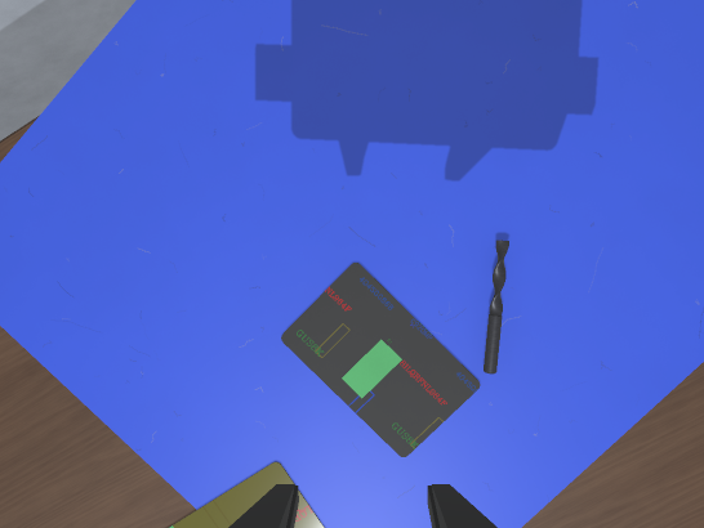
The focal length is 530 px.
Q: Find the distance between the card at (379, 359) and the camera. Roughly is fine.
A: 26 cm.
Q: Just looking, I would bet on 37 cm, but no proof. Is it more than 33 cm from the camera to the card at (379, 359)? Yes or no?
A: No.
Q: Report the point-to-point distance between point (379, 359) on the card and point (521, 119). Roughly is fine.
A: 13 cm.
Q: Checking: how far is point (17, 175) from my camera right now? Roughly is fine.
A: 26 cm.
